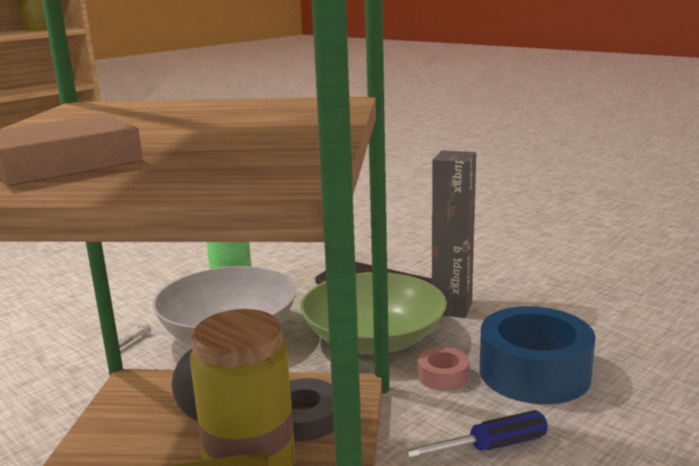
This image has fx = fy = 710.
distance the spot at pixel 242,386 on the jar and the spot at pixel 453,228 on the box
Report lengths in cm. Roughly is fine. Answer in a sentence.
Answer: A straight line from the spot at pixel 242,386 on the jar to the spot at pixel 453,228 on the box would be 37 centimeters long.
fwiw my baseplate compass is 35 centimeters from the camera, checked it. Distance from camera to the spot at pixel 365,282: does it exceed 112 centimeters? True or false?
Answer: False
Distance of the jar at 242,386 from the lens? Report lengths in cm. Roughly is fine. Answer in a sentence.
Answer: The camera sees the jar at 242,386 at a depth of 50 centimeters.
